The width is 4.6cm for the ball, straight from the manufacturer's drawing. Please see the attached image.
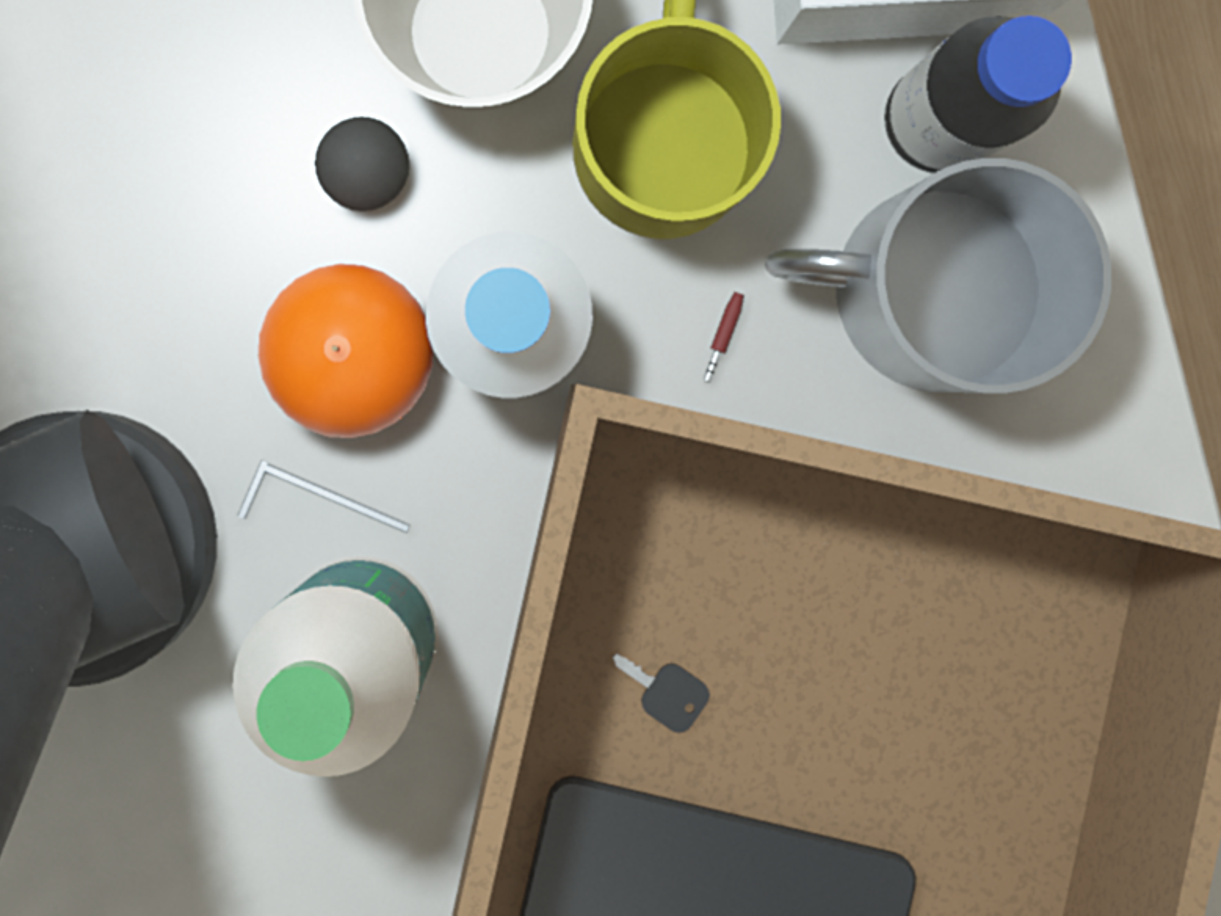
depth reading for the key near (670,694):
91.1cm
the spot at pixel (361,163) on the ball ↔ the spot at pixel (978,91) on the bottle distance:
29.1cm
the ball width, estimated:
4.6cm
